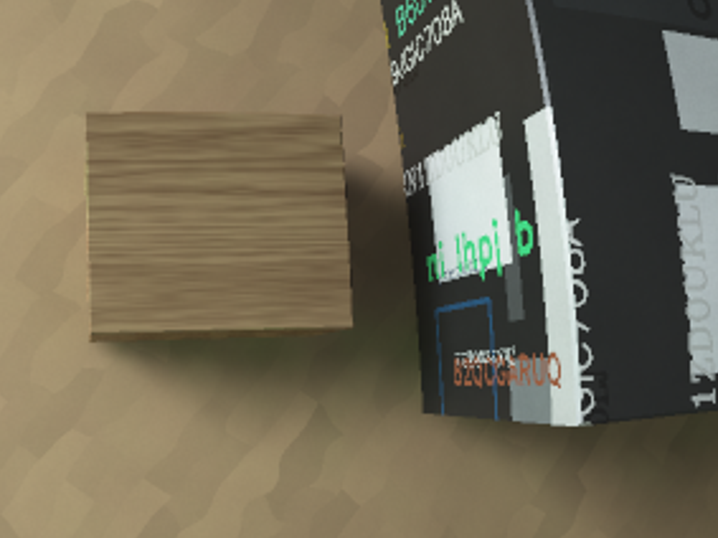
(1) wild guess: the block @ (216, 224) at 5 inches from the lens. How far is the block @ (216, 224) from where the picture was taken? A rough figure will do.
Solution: about 7 inches
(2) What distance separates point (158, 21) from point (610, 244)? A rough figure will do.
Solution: about 5 inches
